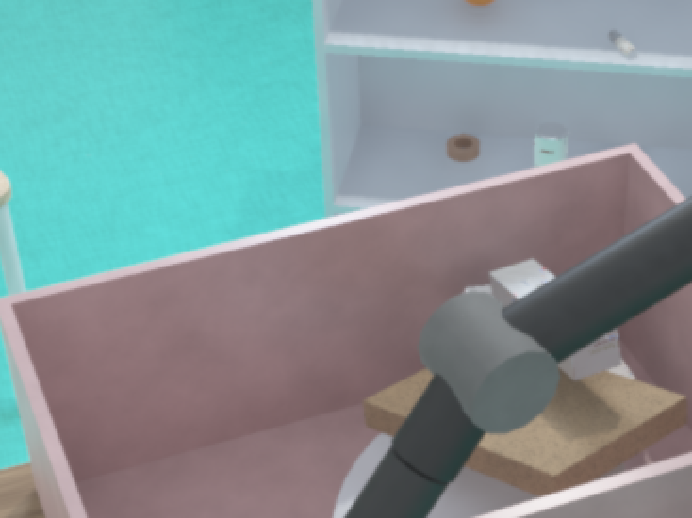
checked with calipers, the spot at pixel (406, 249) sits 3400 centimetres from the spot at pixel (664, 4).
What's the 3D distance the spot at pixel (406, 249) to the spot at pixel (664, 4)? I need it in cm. About 134.9 centimetres, going by the photo. Is 3400 centimetres a typo?
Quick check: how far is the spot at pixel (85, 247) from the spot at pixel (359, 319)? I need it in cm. 185.5 centimetres
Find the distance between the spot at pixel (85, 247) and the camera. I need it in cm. 337.1 centimetres
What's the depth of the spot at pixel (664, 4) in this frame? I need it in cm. 276.9 centimetres
